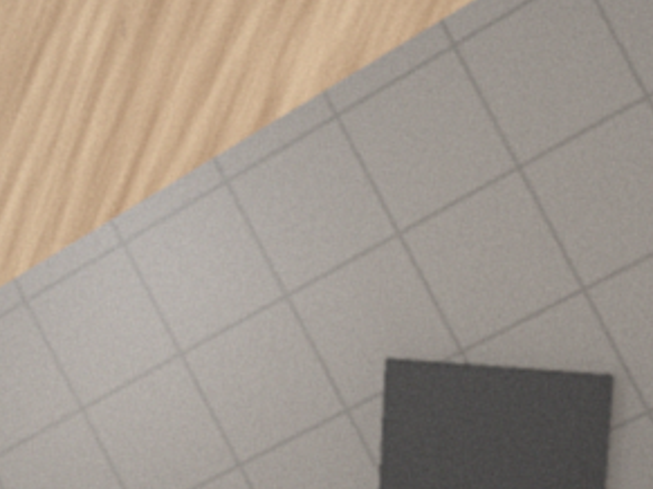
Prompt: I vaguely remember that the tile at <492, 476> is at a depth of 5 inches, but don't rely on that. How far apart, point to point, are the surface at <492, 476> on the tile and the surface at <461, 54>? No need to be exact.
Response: 4 inches

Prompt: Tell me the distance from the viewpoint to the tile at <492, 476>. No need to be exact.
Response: 6 inches

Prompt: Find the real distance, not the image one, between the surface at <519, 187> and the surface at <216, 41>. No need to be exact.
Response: 3 inches

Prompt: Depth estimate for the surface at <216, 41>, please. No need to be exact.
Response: 7 inches

